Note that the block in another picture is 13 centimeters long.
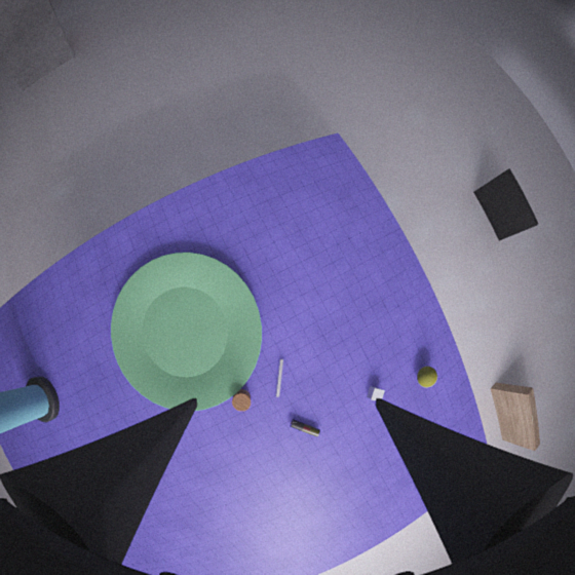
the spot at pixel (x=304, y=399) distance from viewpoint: 40.9 centimeters
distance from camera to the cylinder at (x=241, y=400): 36.8 centimeters
